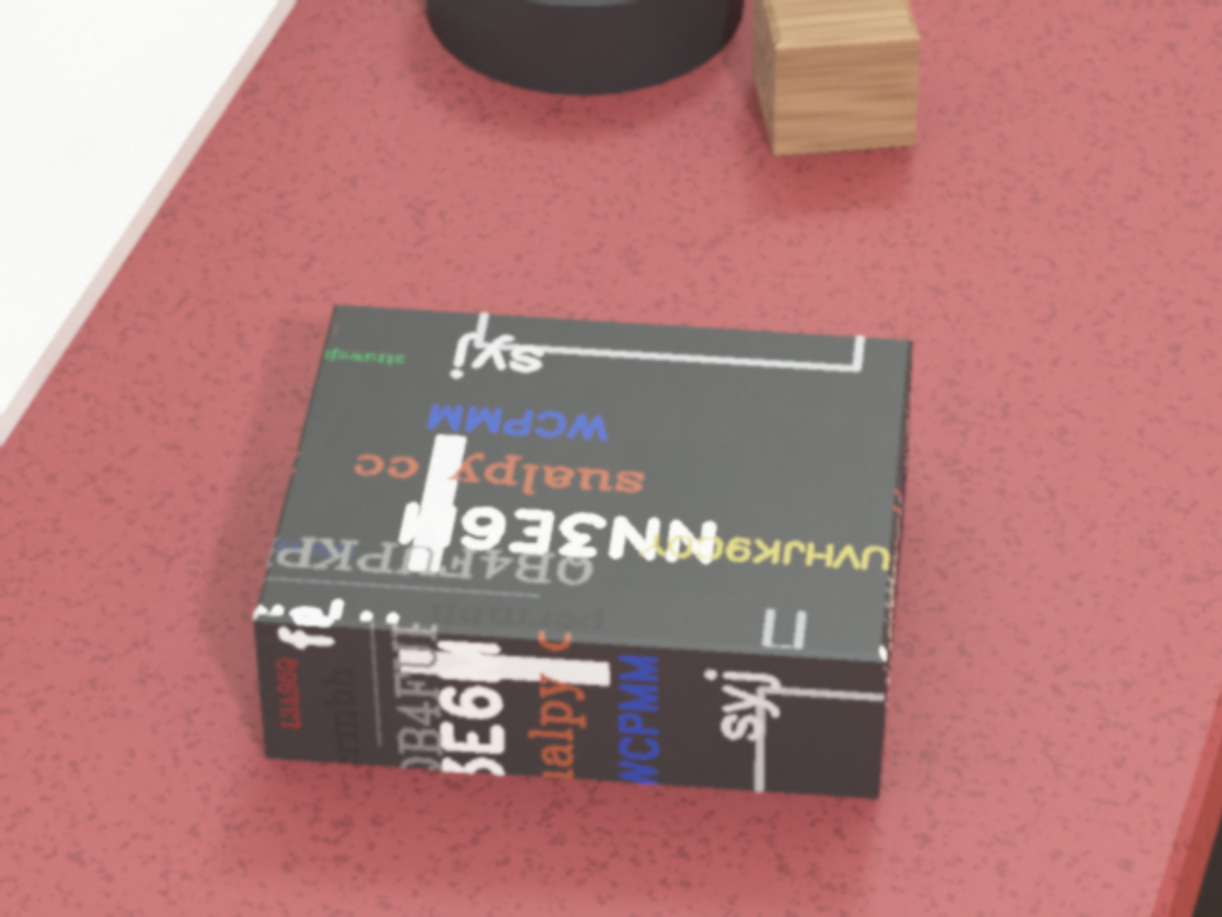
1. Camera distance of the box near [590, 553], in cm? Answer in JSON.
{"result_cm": 61}
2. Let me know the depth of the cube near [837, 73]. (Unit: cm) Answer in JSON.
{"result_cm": 72.1}
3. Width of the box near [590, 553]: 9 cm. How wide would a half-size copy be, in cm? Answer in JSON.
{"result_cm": 4.5}
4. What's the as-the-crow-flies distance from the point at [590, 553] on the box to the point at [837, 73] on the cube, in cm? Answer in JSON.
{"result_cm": 14.1}
